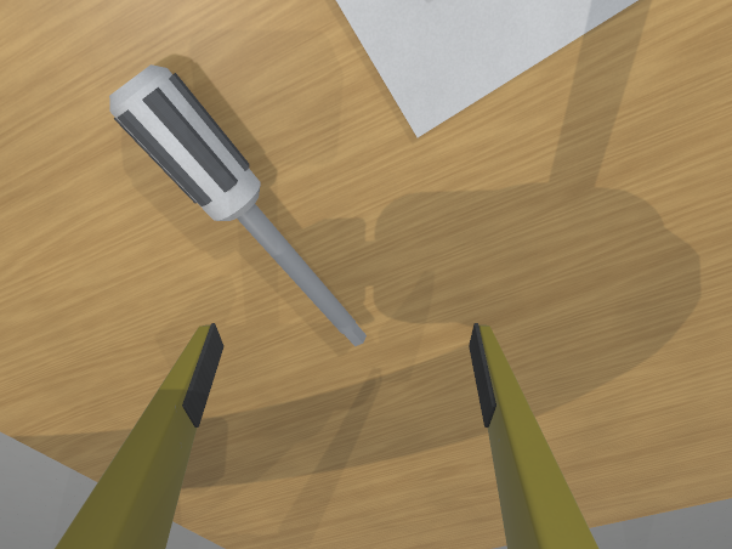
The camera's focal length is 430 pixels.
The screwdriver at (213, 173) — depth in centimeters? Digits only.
13.3
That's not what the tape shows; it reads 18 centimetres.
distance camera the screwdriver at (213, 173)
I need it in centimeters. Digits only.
18
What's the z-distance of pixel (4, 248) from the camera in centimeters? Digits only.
23.3
